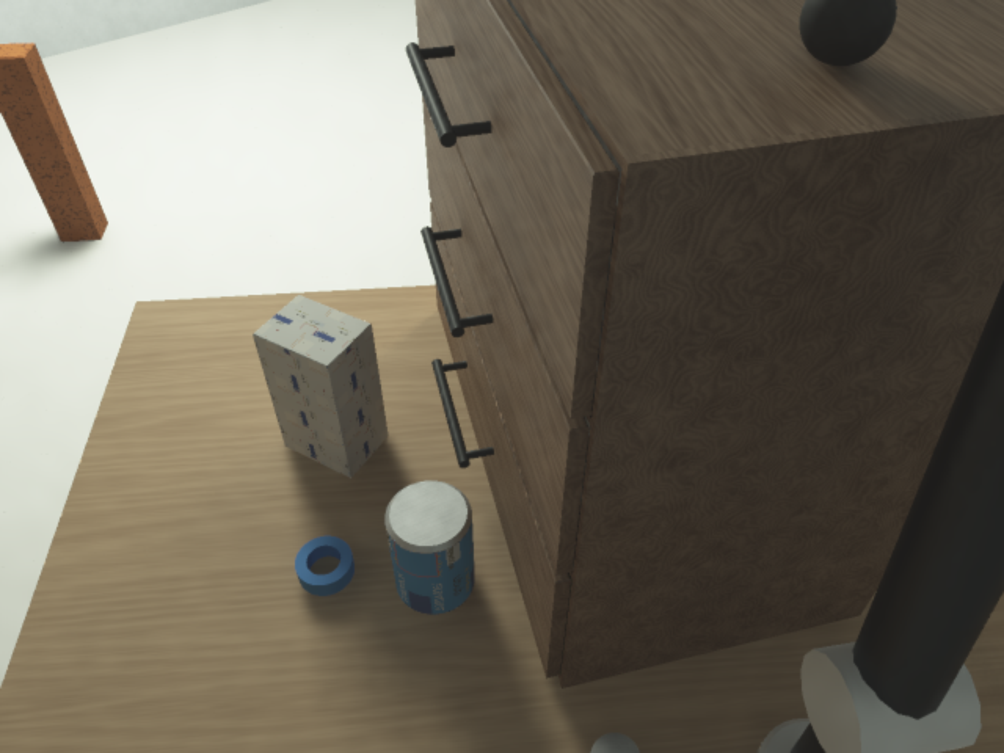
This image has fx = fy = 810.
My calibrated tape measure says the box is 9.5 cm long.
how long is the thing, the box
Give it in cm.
The stated value is 9.5 cm.
